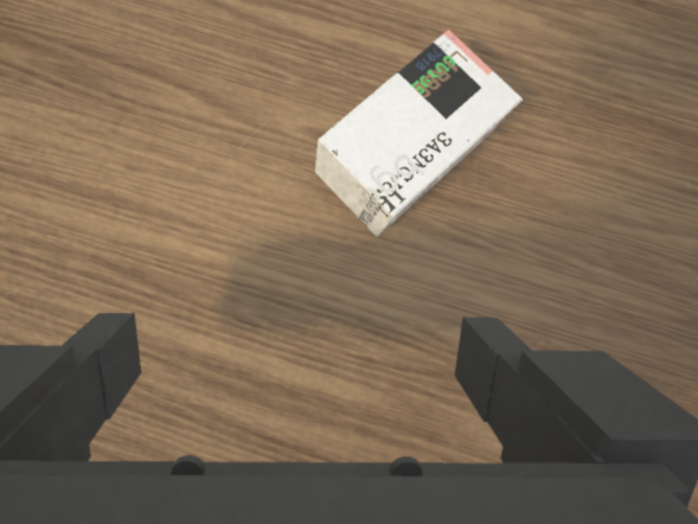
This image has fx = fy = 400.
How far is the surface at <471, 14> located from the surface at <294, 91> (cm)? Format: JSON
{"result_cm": 9.7}
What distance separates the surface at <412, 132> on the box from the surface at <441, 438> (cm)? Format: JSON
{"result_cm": 12.3}
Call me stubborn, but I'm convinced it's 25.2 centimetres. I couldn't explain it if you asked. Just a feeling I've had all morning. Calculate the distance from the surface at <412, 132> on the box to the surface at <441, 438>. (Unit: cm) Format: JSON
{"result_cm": 12.3}
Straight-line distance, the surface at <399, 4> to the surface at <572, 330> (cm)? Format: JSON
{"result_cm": 17.4}
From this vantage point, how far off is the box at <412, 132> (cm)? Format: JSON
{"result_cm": 15.6}
